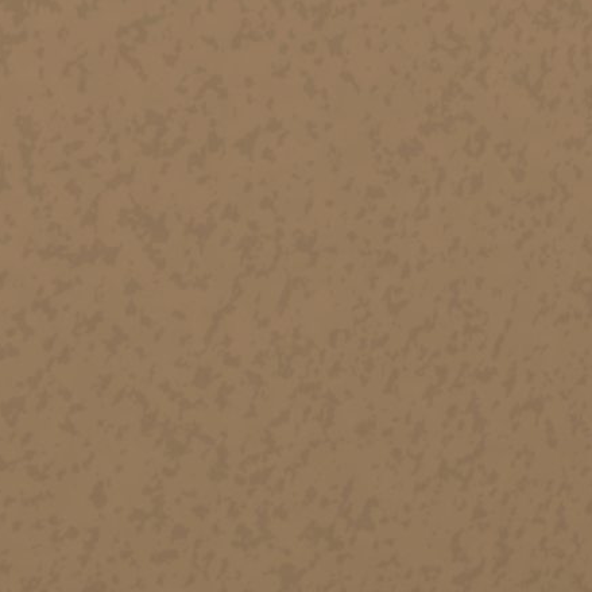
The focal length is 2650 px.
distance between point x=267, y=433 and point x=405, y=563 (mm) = 25
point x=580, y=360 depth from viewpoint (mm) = 261
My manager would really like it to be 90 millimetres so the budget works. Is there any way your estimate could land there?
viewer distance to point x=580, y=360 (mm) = 261
